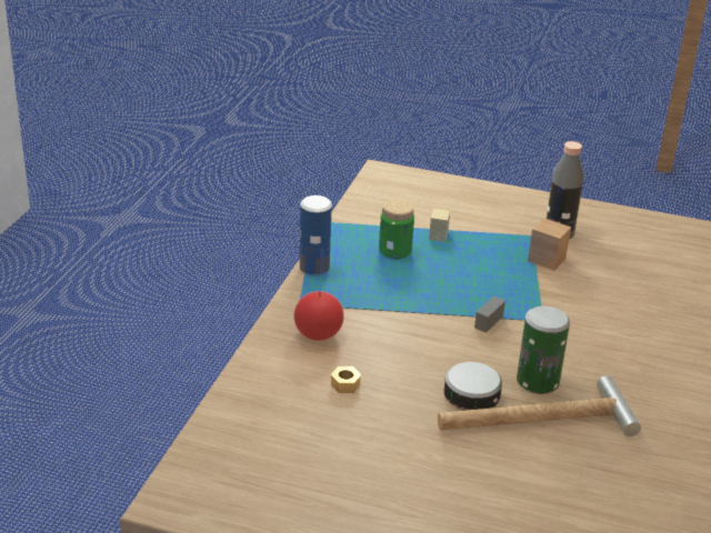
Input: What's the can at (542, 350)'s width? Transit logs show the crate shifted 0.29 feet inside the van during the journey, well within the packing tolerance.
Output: 0.2 feet, roughly.
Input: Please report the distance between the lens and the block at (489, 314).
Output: It's roughly 6.1 feet from the lens.
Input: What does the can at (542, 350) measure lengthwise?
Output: Around 0.4 feet, longest side.
